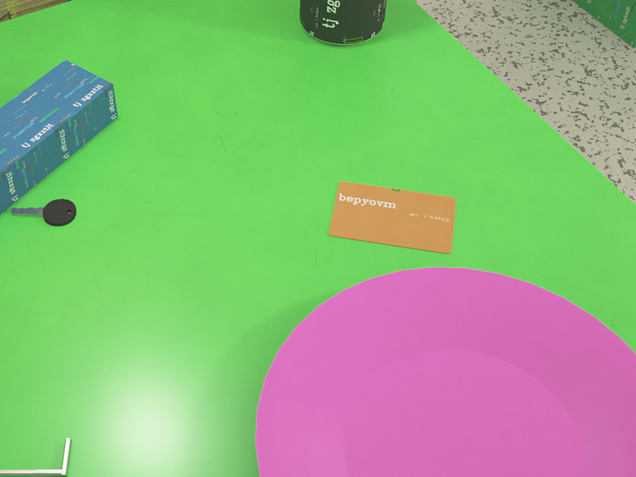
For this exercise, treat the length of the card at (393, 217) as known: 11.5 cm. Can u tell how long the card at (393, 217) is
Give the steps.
True size = 11.5 cm, as given
No estimate is needed, so the answer is 11.5 cm.
